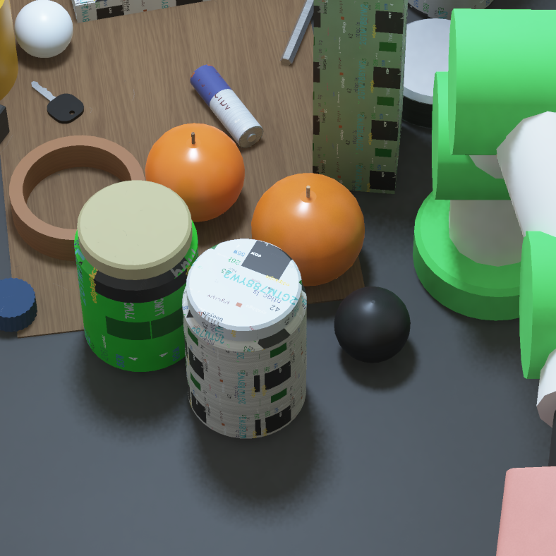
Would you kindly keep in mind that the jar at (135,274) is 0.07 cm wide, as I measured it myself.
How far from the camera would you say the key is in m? 1.77 m
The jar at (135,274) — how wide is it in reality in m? Roughly 0.07 m. The 0.07 cm figure must have the wrong number or unit.
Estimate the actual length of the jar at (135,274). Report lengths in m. 0.13 m
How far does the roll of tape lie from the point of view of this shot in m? 1.73 m
